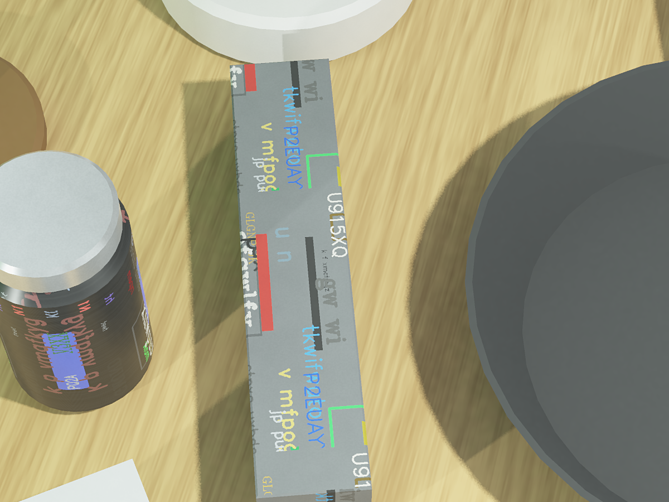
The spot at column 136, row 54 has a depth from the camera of 31.2 inches.
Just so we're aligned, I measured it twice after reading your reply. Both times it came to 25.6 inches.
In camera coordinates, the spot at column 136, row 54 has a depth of 25.6 inches.
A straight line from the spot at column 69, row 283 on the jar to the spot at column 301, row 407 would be 3.4 inches long.
